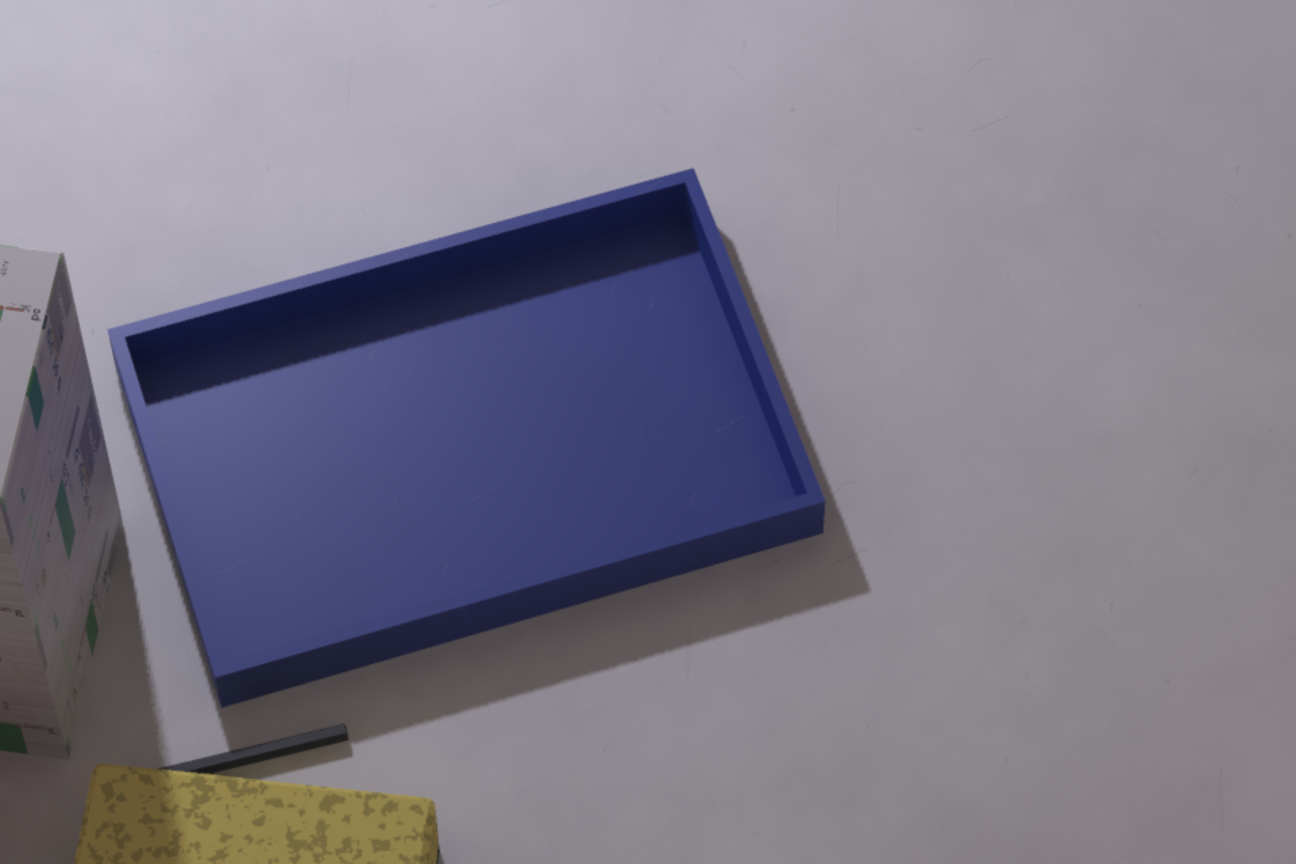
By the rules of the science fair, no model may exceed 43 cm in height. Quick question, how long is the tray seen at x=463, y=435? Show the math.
Distance ≈ 143.7 cm
Edges: (164, 518), (763, 345)
Size in the image = √((763 − 164)² + (518 − 345)²) = 623 px
Focal length ≈ 4400 px
Actual size = distance × size in the image / focal length = 143.7 × 623 / 4400 = 20.3 cm
